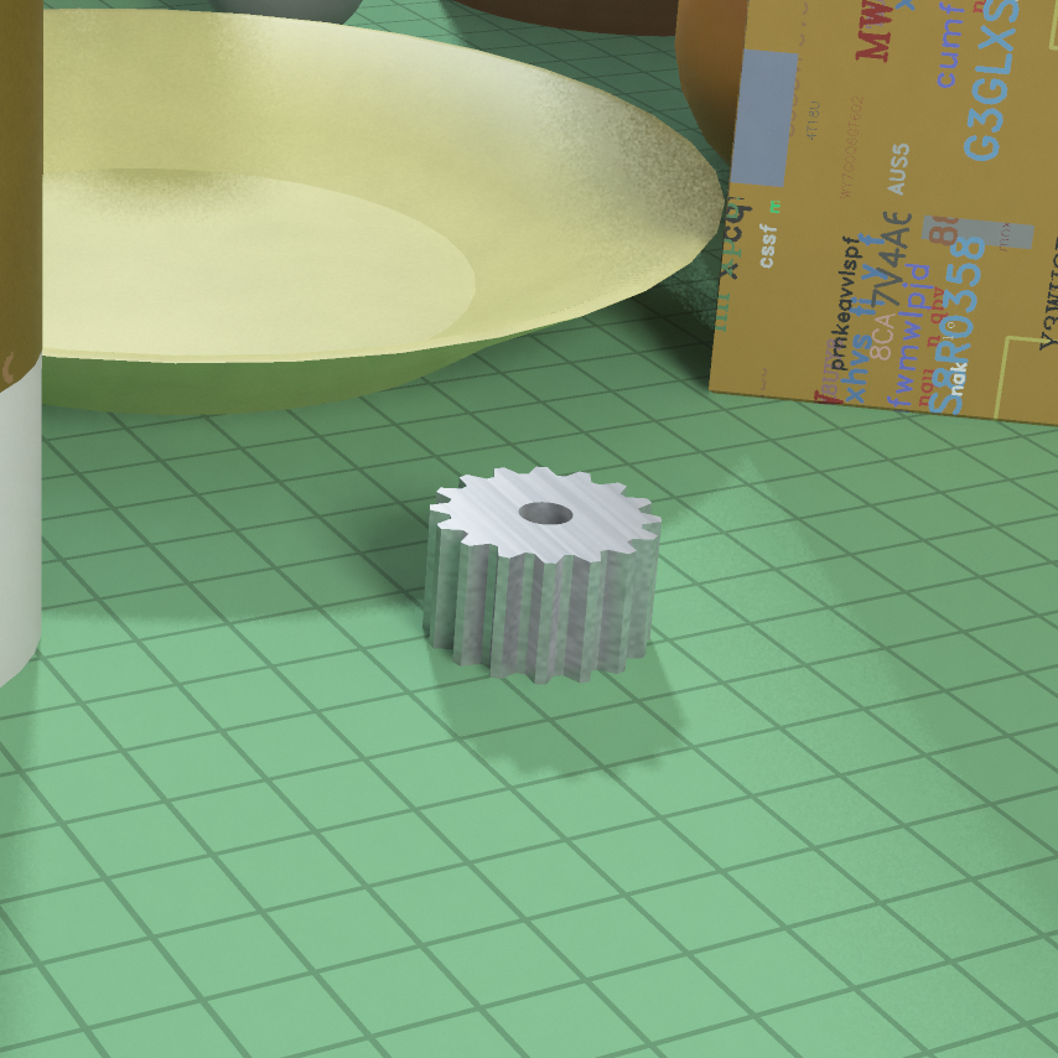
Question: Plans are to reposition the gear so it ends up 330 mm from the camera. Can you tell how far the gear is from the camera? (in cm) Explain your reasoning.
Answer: Actual size ≈ 3.0 cm
Edge pixels: (427, 564), (655, 587)
Size in pixels = √((655 − 427)² + (587 − 564)²) = 229 px
Focal length ≈ 2930 px
Distance from the camera = focal length × actual size / size in pixels = 2930 × 3.0 / 229 = 38.4 cm
